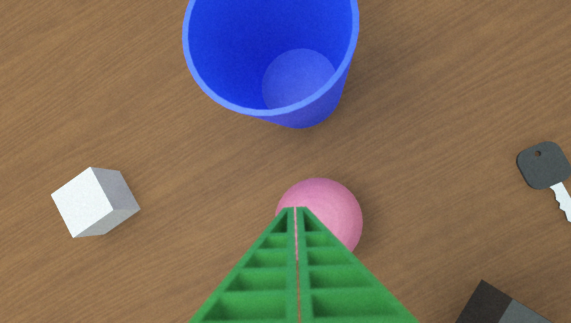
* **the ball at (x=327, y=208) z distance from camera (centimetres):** 24.3
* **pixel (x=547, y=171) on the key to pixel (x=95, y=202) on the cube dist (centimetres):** 30.5
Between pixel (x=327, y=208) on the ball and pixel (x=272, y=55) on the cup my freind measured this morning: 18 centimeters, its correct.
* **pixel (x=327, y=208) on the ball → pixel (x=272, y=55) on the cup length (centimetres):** 18
